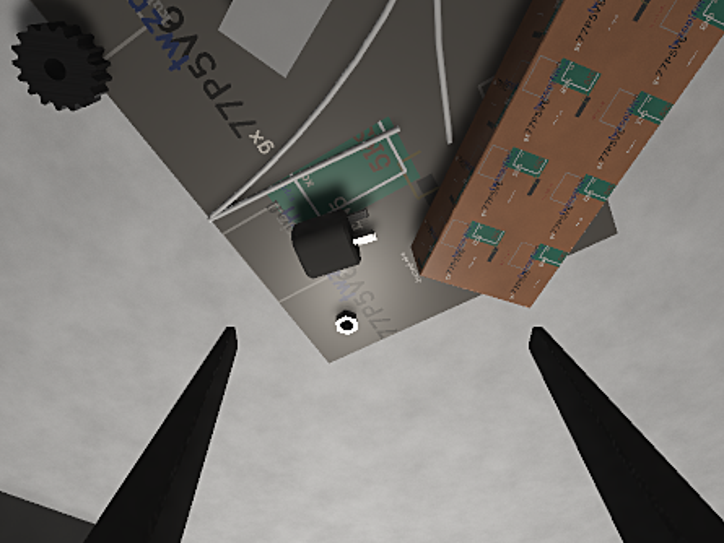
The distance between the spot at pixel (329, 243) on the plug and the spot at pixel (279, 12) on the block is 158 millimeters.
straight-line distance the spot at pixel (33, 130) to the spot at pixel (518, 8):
356 millimeters
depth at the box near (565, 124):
292 millimeters
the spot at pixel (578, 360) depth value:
473 millimeters
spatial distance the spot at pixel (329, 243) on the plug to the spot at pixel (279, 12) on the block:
158 millimeters
